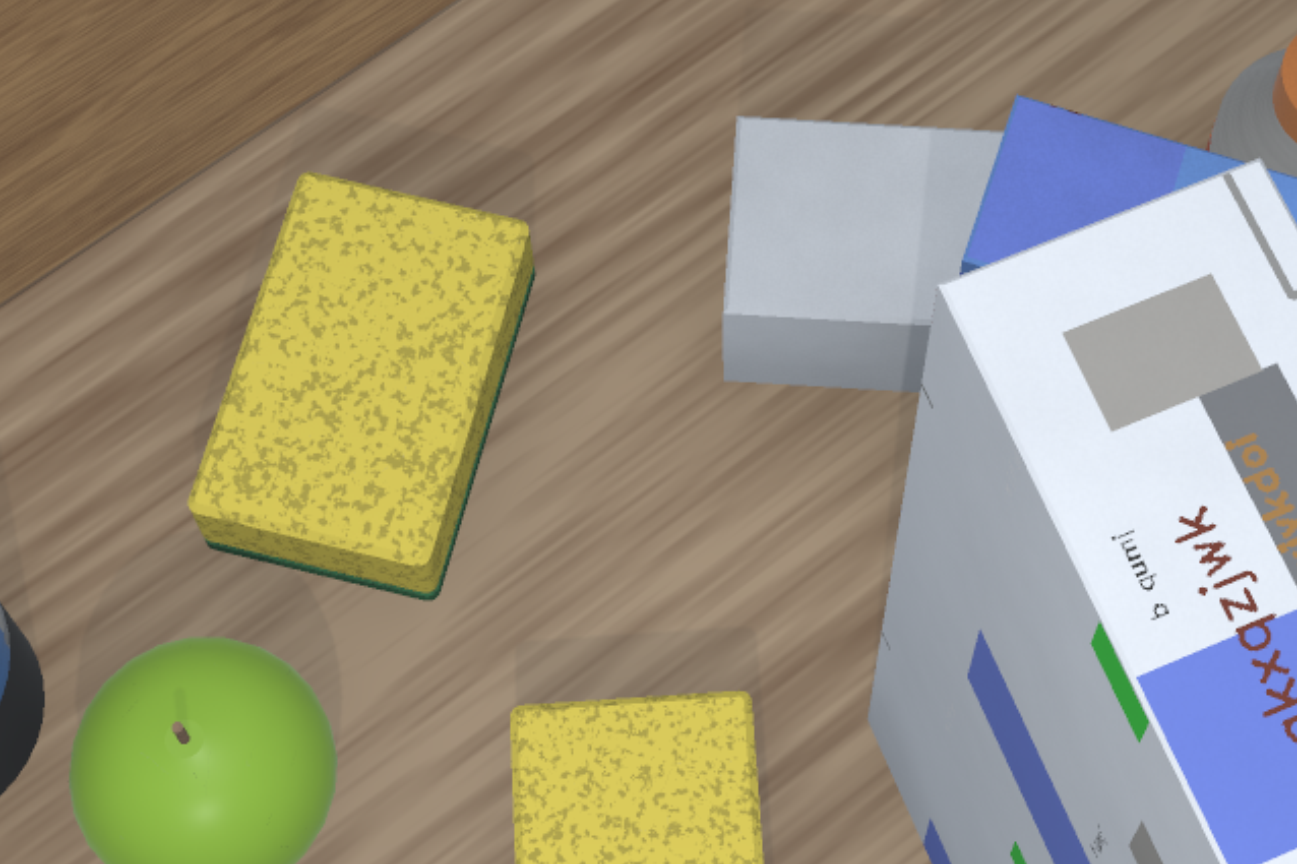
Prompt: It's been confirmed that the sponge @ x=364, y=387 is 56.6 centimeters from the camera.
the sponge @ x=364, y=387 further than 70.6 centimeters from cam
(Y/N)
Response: N

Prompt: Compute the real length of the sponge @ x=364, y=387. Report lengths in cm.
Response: 7.4

